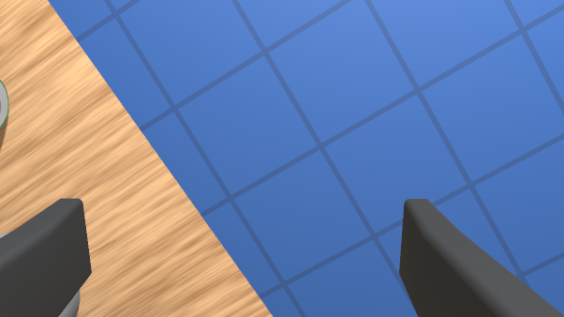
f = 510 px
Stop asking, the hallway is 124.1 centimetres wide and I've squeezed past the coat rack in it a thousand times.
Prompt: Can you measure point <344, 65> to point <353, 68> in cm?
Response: 0.4 centimetres

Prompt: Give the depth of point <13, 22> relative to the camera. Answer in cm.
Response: 23.2 centimetres

